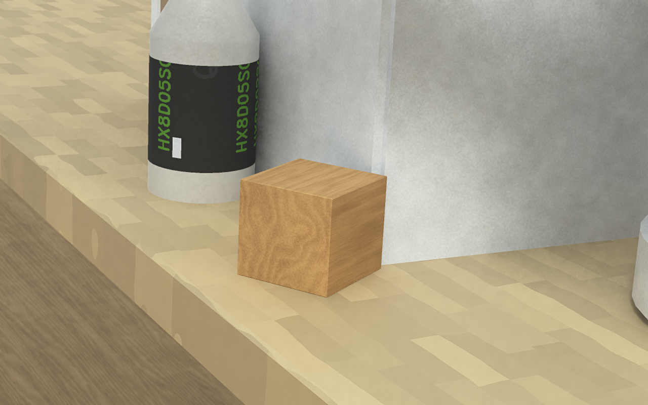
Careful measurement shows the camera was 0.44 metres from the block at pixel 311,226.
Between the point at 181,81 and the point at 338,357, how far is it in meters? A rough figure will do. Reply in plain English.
It comes to 0.18 metres.
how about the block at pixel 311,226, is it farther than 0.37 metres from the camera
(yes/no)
Yes.
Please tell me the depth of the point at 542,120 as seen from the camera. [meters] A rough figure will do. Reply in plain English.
It's 0.49 metres away.
